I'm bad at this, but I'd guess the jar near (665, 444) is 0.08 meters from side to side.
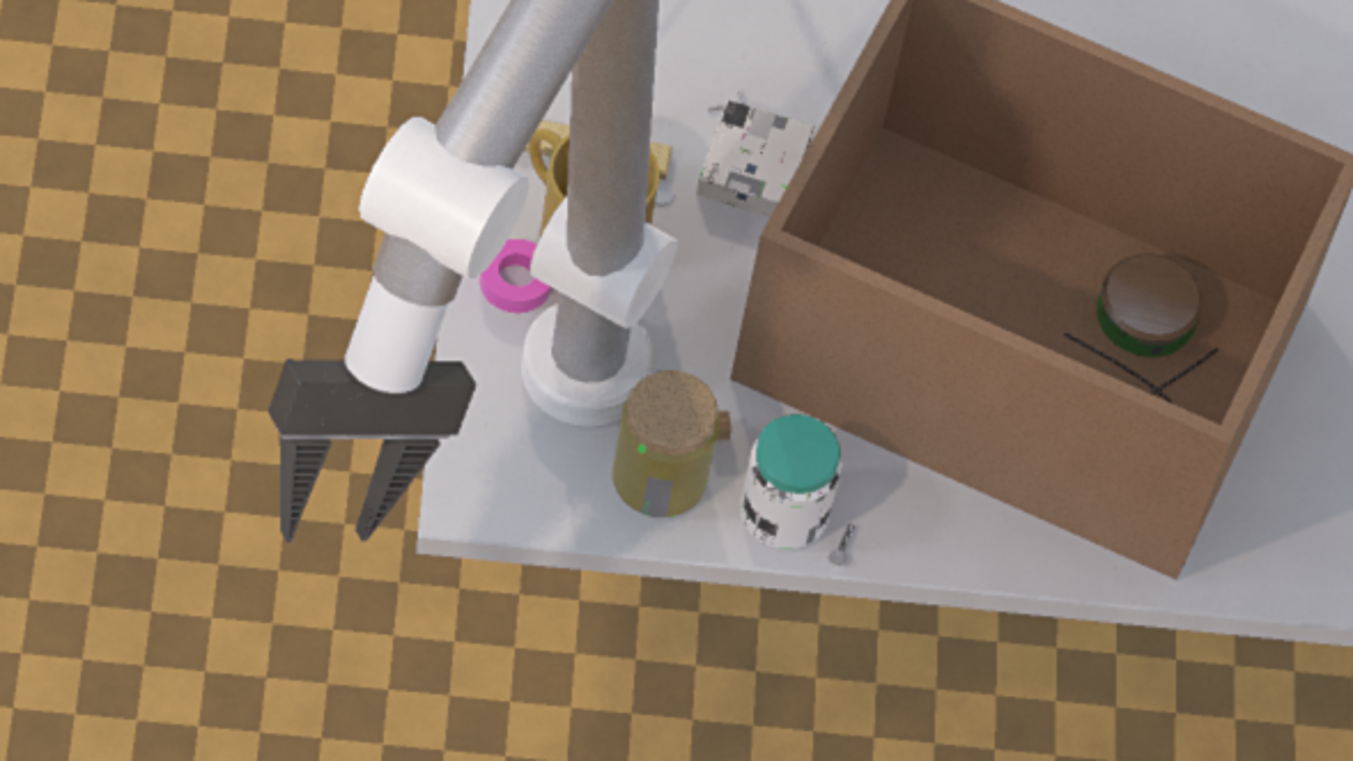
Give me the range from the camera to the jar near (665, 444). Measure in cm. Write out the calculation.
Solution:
Physical size ≈ 7.6 cm
Edge pixels: (618, 434), (712, 453)
Size in pixels = √((712 - 618)² + (453 - 434)²) = 96 px
Focal length ≈ 4900 px
Depth = focal length × physical size / size in pixels = 4900 × 7.6 / 96 = 387.9 cm
